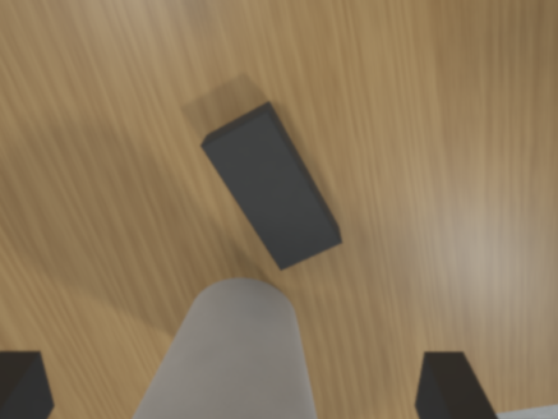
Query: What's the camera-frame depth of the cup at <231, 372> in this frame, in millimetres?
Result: 168
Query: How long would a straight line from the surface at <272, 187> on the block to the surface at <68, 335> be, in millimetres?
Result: 154
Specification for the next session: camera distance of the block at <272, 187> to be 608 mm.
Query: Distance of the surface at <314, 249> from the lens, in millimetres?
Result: 208
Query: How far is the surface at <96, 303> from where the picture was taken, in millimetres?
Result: 247
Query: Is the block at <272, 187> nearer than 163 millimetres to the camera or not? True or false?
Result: False.
